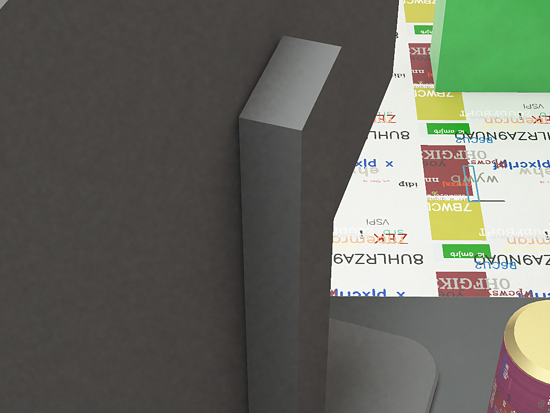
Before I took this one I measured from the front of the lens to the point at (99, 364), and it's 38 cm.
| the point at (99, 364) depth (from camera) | 38 cm |
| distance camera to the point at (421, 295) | 189 cm |
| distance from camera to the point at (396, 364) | 75 cm |
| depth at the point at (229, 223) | 50 cm |
